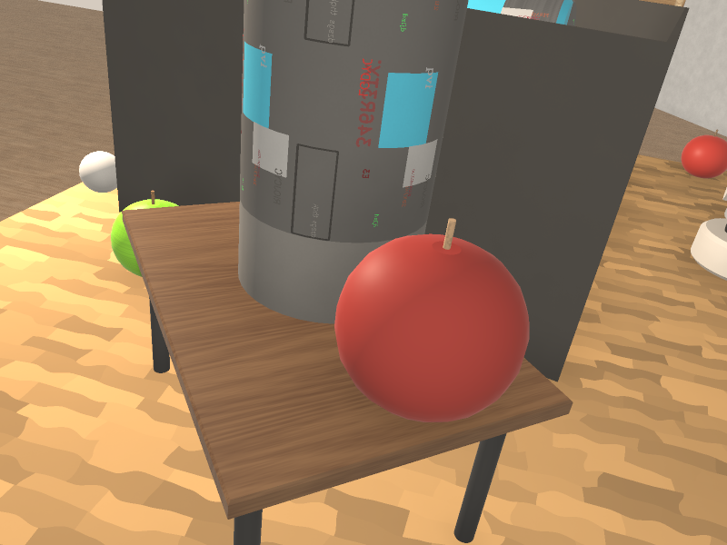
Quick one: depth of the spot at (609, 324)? The camera is 48.9 centimeters from the spot at (609, 324).
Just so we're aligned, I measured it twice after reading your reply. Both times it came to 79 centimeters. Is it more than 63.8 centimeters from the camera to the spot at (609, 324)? Yes.
